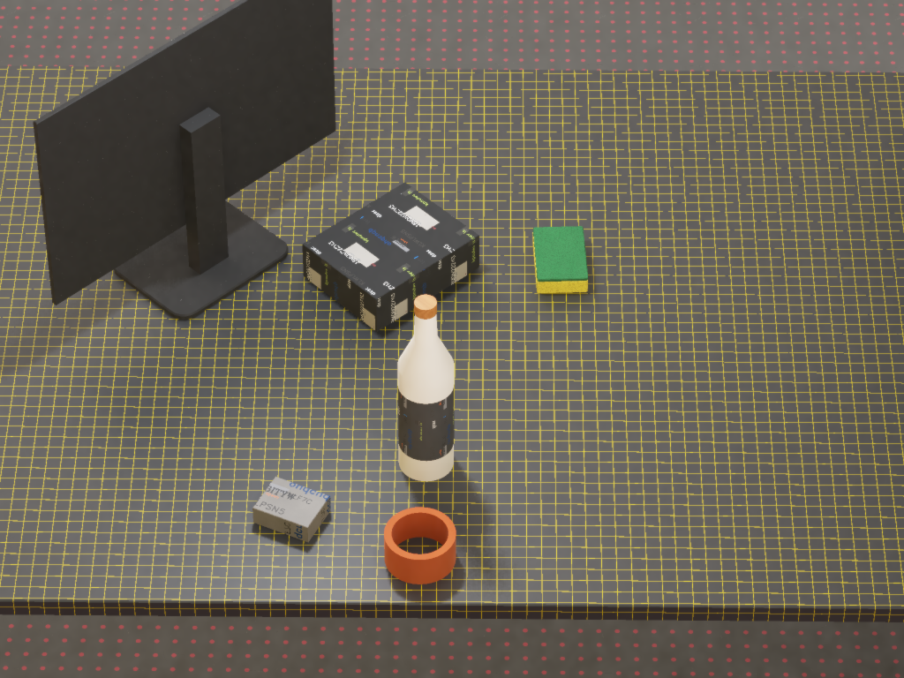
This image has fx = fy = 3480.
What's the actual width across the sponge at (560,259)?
The sponge at (560,259): about 0.07 meters.
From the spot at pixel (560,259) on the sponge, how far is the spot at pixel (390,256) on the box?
My estimate is 0.25 meters.
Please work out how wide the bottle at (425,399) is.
Maybe 0.07 meters.
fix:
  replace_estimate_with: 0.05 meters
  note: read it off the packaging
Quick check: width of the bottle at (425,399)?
You said it's 0.05 meters.
